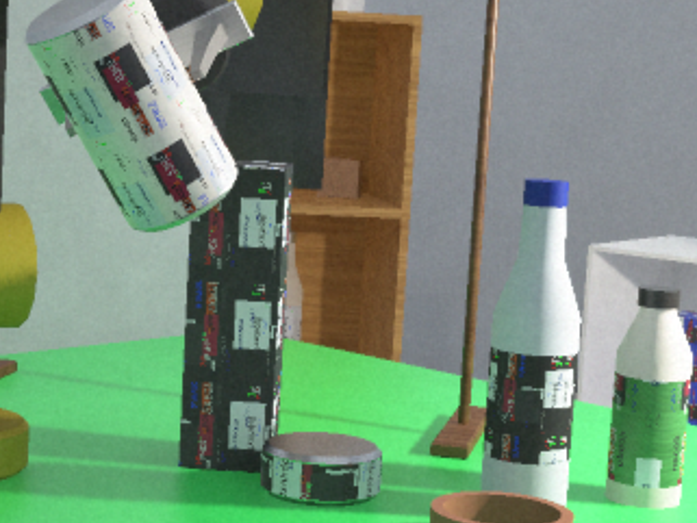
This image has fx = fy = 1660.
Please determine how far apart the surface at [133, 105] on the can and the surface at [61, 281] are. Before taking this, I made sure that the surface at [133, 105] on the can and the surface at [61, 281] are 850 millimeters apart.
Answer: 850 millimeters
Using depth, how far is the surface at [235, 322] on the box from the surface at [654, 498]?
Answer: 324 millimeters
